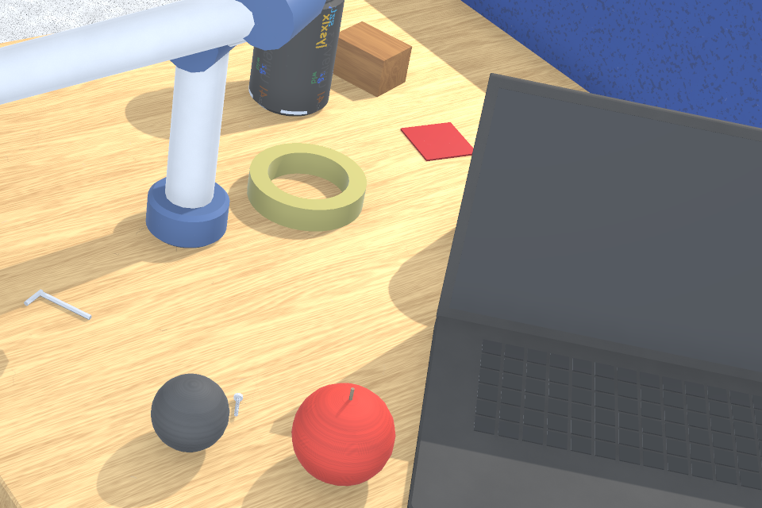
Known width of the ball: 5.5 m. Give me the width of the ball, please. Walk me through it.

5.5 m can't be right, so I'll go by the picture.
Depth ≈ 100.2 cm
Endpoints: (151, 413), (228, 413)
Span in pixels = 228 - 151 = 77 px
Focal length ≈ 1400 px
Physical span = depth * span in pixels / focal length = 100.2 * 77 / 1400 = 5.5 cm
